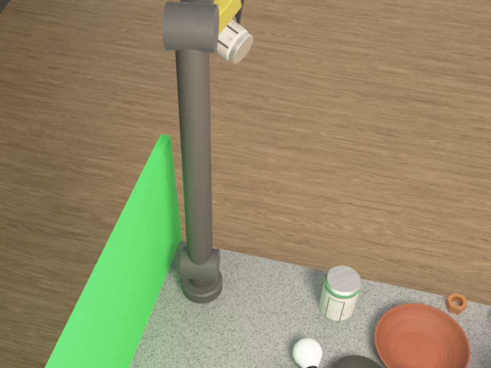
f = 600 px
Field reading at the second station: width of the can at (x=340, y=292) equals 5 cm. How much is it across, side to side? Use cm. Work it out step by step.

Physical span = 5.0 cm (your figure)
So the width is 5.0 cm.
